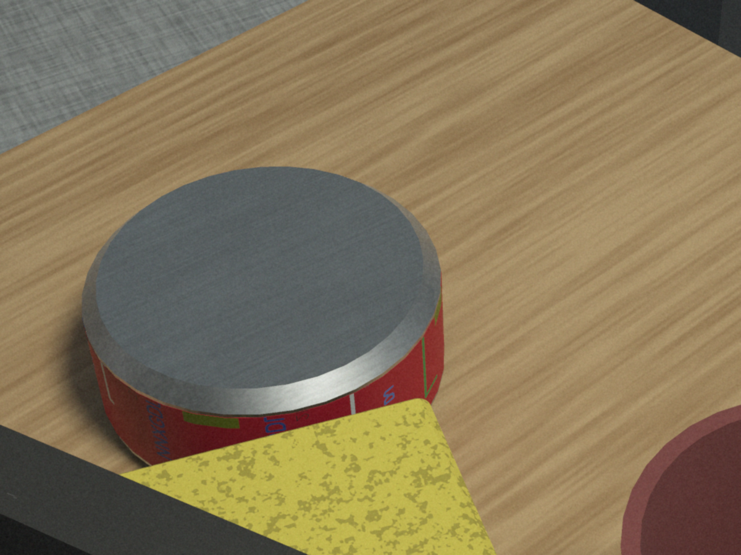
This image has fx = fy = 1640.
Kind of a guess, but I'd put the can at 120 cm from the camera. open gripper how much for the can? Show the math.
Depth ≈ 38.1 cm
Endpoints: (88, 340), (439, 264)
Apparent size = √((439 - 88)² + (340 - 264)²) = 359 px
Real size = depth · apparent size / focal length = 38.1 · 359 / 1640 = 8.3 cm
